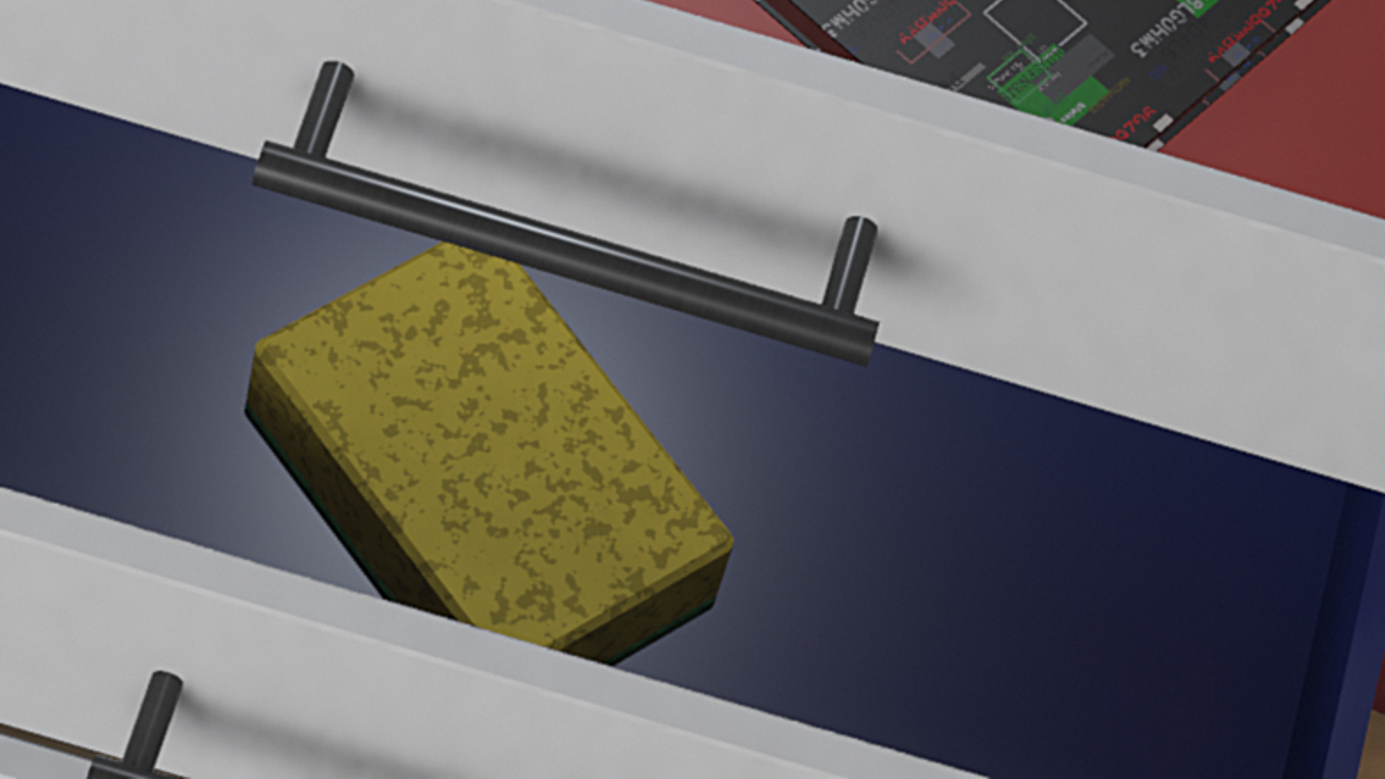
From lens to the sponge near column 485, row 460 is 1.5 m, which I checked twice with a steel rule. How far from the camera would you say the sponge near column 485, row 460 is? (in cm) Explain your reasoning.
Depth ≈ 150.0 cm (your figure)
There's nothing to calculate: the depth is 150.0 cm.
